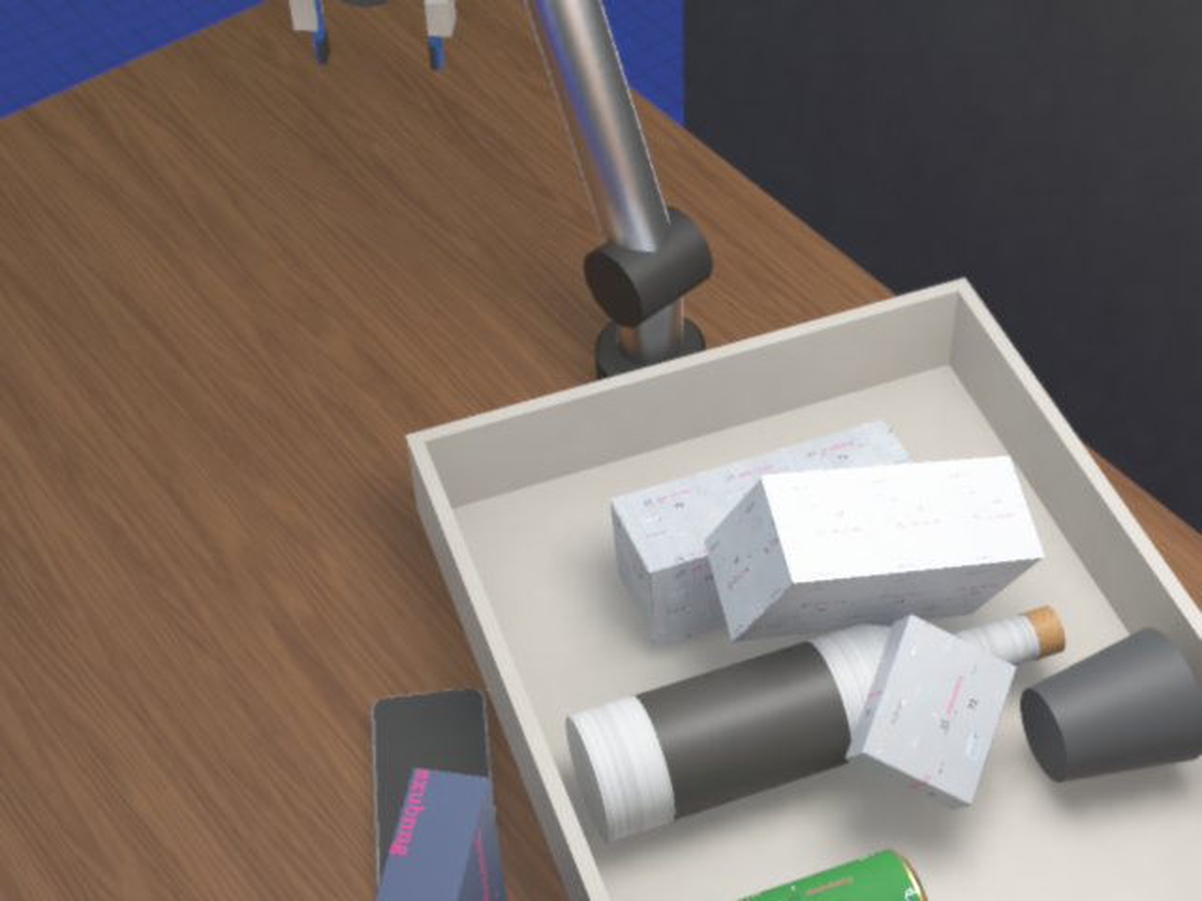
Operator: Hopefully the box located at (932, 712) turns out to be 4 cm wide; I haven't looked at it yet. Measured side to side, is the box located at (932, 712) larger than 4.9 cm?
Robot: yes
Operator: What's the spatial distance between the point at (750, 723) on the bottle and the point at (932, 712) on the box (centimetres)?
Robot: 10.3 cm
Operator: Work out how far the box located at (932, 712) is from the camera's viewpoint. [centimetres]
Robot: 116.2 cm
